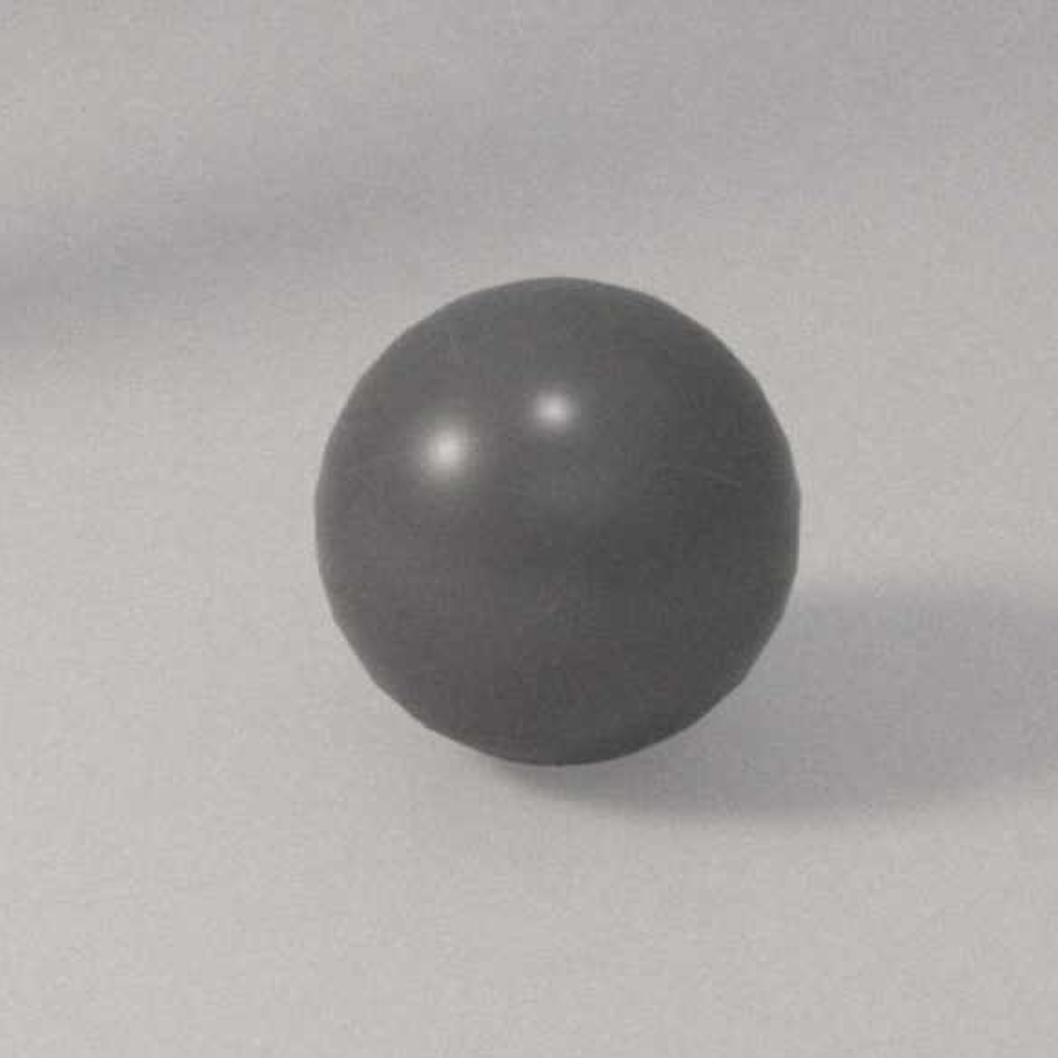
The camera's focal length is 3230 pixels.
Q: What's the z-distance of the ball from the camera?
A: 16.2 inches.
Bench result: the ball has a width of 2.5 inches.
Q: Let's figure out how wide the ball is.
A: 2.5 inches.
